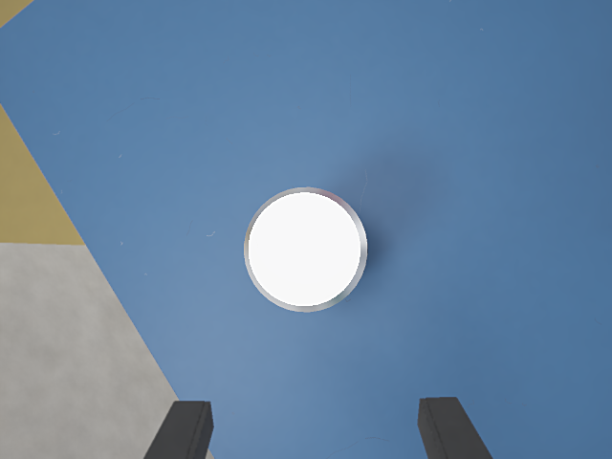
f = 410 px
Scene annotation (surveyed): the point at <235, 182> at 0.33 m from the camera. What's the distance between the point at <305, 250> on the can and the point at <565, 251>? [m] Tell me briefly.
0.201 m
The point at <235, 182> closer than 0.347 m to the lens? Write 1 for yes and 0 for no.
1
